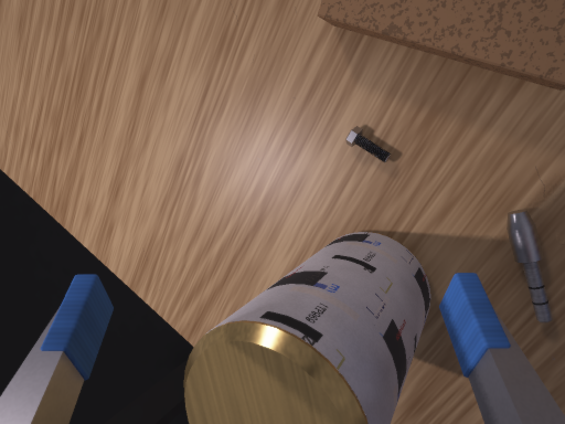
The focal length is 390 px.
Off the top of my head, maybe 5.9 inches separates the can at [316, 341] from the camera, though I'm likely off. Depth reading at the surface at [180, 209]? 11 inches
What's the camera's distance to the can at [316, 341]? 4.4 inches
